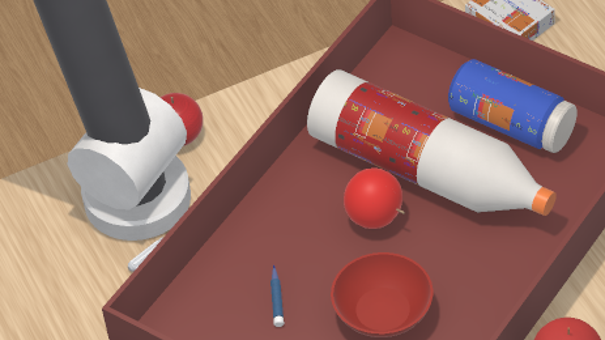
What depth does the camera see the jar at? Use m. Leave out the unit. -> 2.6
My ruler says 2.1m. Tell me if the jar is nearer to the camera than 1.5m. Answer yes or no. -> No
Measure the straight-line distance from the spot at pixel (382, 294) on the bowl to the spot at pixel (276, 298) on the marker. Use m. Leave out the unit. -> 0.1
